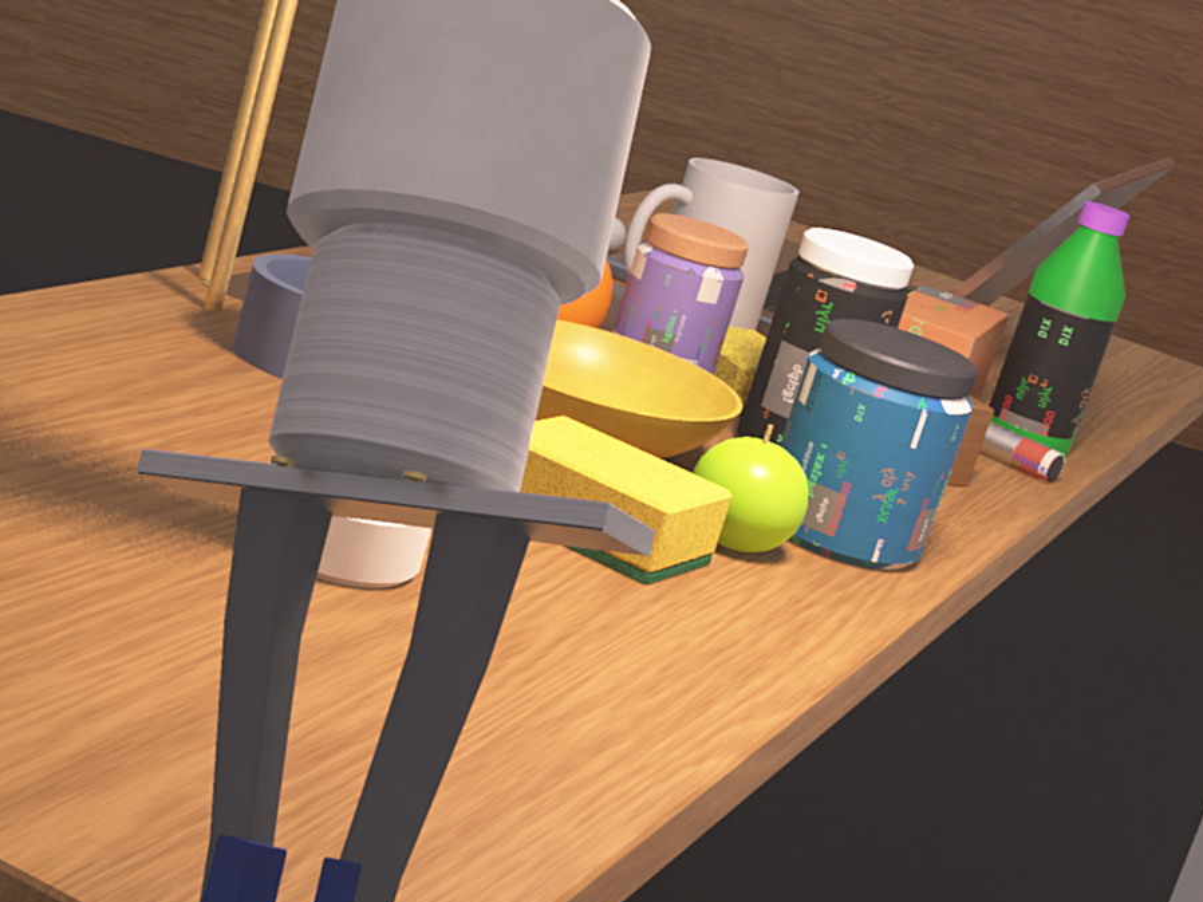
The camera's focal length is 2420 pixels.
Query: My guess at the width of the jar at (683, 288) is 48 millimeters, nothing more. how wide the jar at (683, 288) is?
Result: Approximately 65 millimeters
